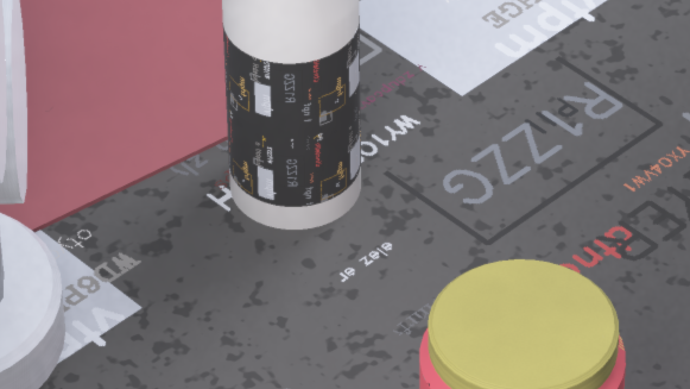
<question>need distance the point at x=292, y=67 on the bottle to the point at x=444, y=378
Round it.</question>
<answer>~0.2 m.</answer>
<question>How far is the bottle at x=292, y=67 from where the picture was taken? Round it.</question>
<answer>~1.7 m.</answer>
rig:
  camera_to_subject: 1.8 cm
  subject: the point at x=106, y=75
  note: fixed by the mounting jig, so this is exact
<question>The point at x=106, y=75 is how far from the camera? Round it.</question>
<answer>About 1.8 m, going by the photo. Is 1.8 cm a typo?</answer>
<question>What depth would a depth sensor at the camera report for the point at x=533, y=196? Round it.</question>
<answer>~1.8 m.</answer>
